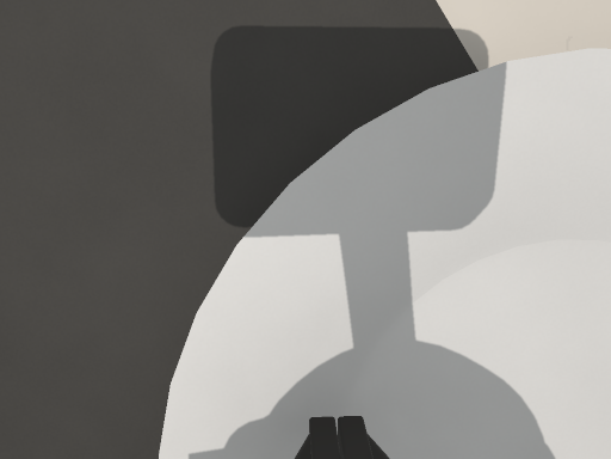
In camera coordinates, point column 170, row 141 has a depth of 134 millimetres.
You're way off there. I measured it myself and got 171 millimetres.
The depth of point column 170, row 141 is 171 millimetres.
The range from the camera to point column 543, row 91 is 155 millimetres.
